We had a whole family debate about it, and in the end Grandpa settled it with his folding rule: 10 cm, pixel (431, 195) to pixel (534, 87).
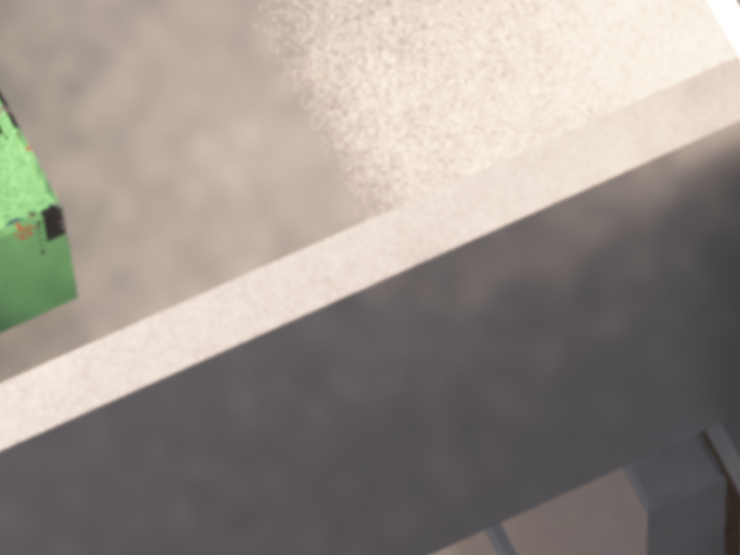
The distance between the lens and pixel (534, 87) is 90 cm.
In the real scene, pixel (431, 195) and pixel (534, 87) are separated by 10 cm, point to point.
